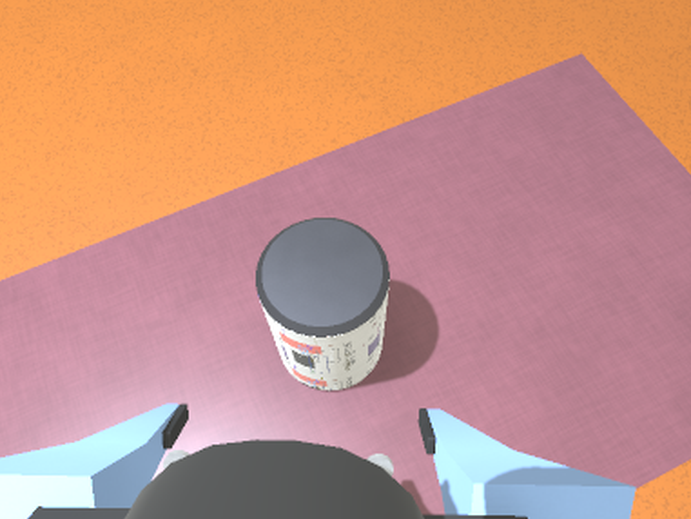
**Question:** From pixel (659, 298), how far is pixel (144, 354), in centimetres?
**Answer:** 38 centimeters.

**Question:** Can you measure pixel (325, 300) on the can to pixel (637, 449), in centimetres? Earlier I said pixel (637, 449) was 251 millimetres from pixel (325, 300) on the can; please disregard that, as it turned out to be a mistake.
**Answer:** 23.7 centimeters.

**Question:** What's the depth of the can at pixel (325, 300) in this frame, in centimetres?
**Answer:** 29.4 centimeters.

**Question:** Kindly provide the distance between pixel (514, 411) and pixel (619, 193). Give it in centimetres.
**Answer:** 20.7 centimeters.

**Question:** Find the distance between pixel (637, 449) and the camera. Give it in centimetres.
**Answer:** 35.8 centimeters.

